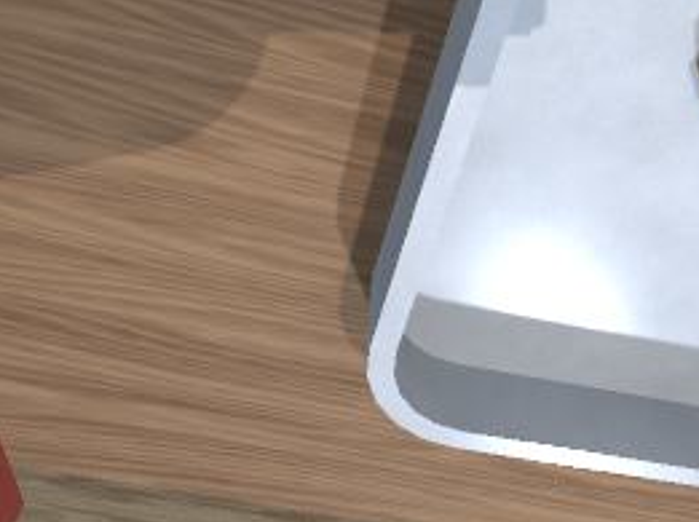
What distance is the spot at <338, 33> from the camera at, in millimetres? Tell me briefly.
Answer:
Roughly 217 mm.
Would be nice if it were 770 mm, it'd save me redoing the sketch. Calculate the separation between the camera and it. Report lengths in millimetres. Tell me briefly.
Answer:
Approximately 217 mm.
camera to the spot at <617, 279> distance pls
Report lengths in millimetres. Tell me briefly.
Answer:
It's roughly 260 mm from the lens.
